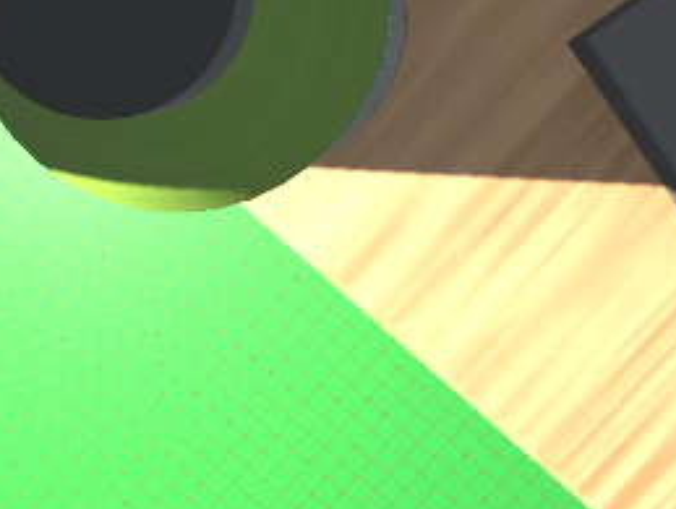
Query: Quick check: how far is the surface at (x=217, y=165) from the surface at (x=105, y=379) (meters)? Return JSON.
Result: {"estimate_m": 0.87}
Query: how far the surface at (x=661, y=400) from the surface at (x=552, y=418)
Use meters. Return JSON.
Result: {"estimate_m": 0.023}
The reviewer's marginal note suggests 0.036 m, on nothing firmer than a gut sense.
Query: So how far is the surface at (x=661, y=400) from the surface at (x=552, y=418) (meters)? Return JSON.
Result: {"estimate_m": 0.023}
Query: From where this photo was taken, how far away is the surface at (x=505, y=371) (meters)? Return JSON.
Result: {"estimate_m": 0.275}
